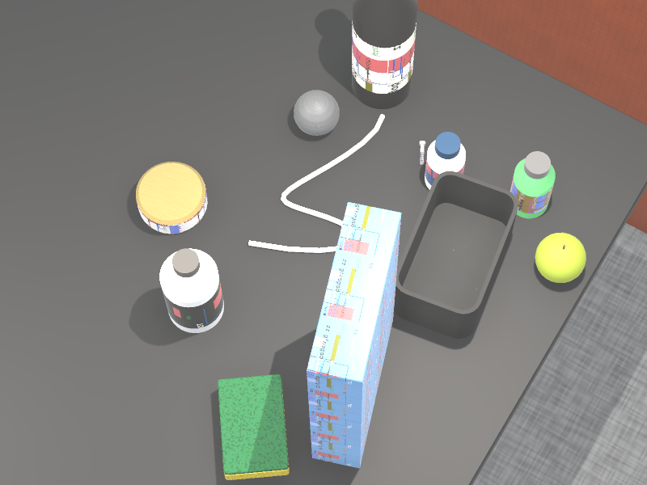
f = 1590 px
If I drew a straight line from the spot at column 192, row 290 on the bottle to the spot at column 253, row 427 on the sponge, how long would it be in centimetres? 17
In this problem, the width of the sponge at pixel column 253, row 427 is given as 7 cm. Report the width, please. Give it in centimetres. 7
